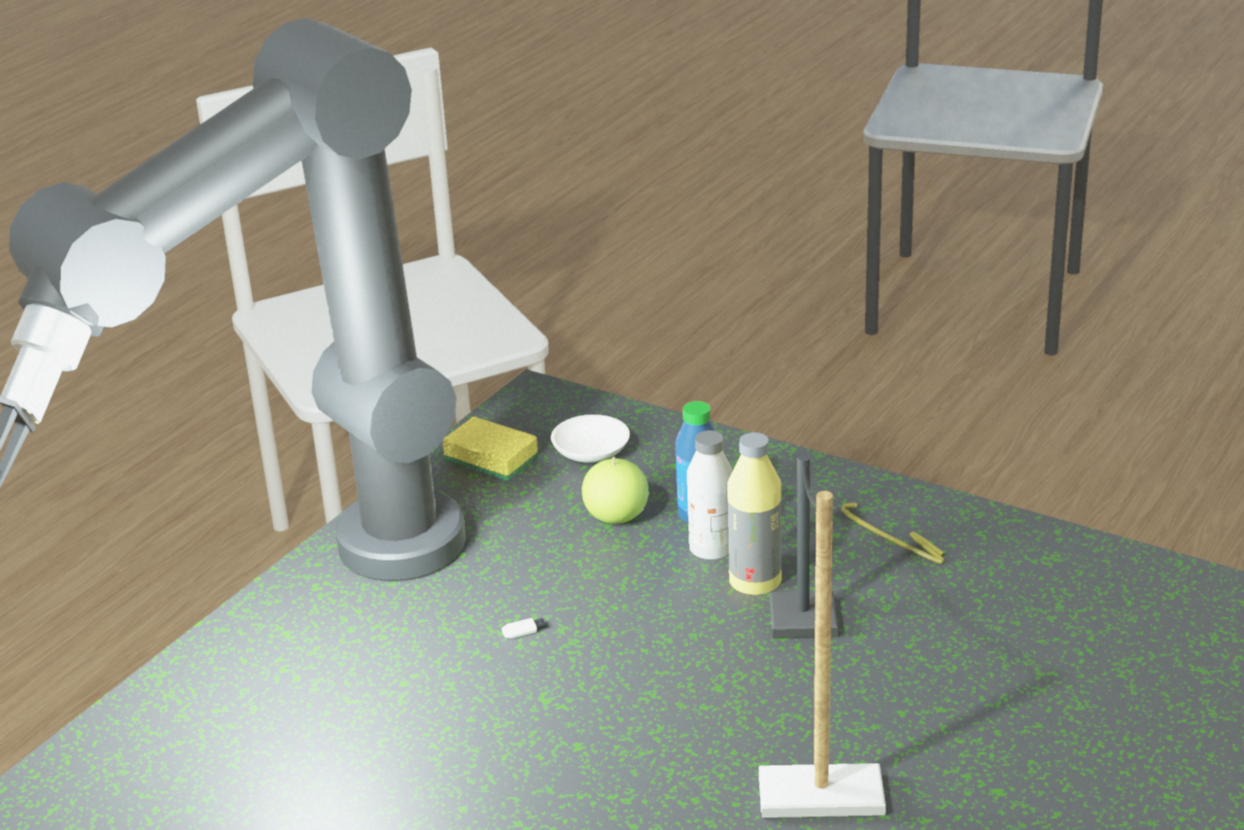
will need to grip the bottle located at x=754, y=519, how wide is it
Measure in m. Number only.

0.06

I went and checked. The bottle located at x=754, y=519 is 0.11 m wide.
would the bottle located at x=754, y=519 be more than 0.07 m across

yep

